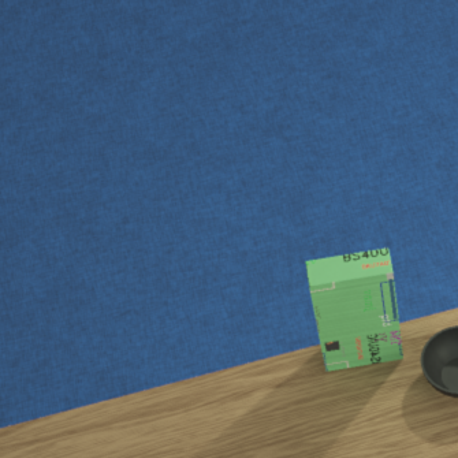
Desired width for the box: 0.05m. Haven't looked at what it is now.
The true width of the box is 0.09m.
